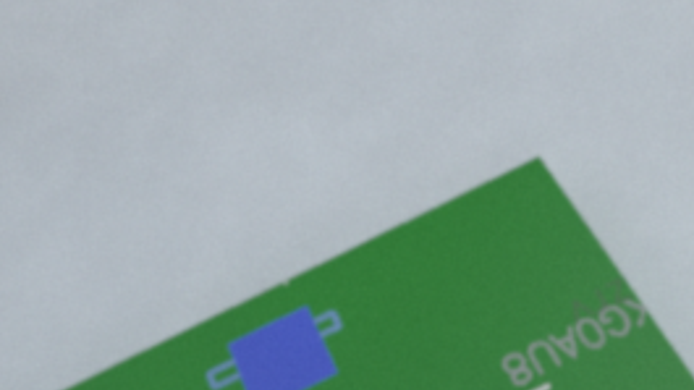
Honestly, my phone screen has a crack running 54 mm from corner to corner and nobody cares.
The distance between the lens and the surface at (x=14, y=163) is 339 mm.
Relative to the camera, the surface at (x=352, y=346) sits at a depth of 251 mm.
